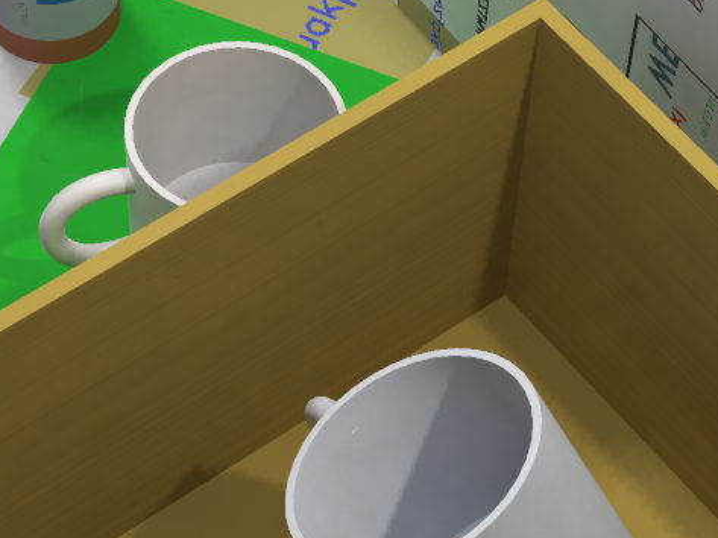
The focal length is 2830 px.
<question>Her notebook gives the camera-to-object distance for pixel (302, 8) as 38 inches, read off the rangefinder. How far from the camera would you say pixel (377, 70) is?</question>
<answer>The z-distance from the camera to pixel (377, 70) is 37.4 inches.</answer>
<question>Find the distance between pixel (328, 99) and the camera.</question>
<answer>The camera is separated from pixel (328, 99) by 34.2 inches.</answer>
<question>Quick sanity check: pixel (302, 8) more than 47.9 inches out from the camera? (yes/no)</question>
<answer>No.</answer>
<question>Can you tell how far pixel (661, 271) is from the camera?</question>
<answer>Pixel (661, 271) is at a depth of 31.5 inches.</answer>
